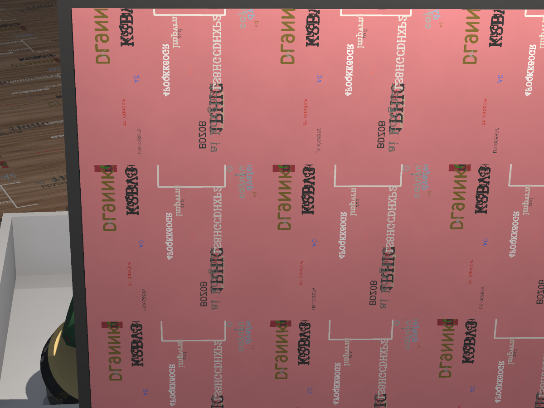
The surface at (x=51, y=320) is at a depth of 135.9 cm.
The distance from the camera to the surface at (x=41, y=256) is 144.3 cm.
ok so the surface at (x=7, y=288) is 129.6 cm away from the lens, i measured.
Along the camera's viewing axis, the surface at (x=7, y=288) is 129.6 cm out.
